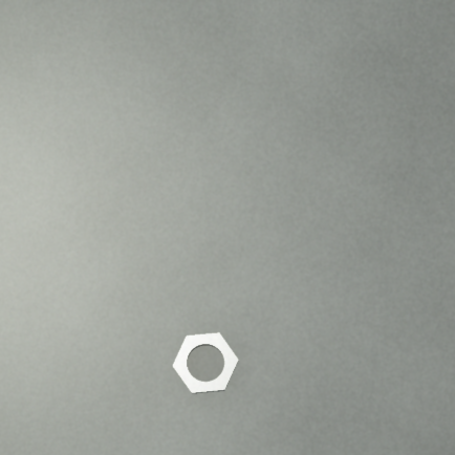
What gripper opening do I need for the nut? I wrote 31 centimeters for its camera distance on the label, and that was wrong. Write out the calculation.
Distance from the camera ≈ 66.9 cm
Edge pixels: (173, 366), (237, 360)
Apparent size = √((237 - 173)² + (366 - 360)²) = 64 px
Focal length ≈ 3970 px
Physical size = distance from the camera × apparent size / focal length = 66.9 × 64 / 3970 = 1.1 cm
